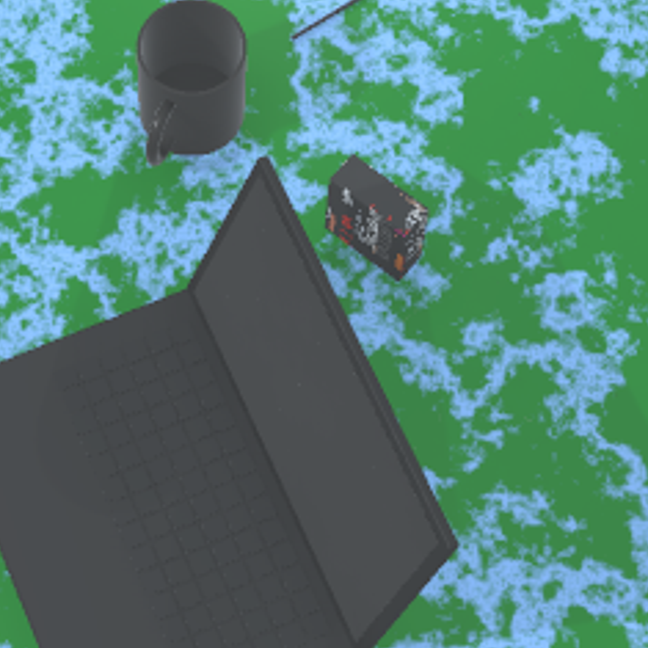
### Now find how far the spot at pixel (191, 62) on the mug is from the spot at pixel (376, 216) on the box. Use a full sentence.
The segment joining the spot at pixel (376, 216) on the box and the spot at pixel (191, 62) on the mug has a length of 0.23 meters.

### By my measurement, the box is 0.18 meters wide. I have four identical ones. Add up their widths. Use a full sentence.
That comes to 0.72 meters.

